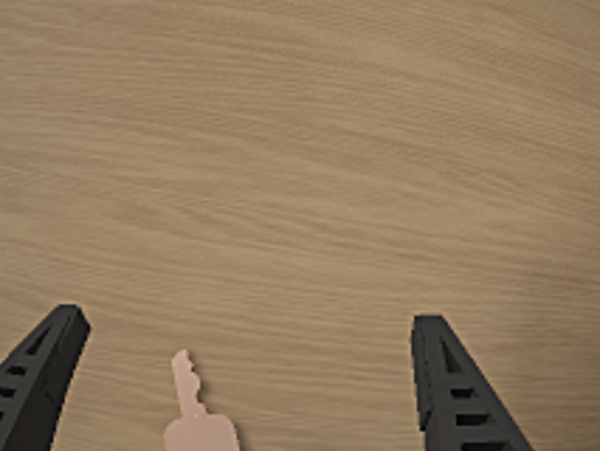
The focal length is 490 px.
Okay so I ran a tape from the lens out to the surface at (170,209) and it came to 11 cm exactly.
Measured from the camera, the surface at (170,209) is 11 cm away.
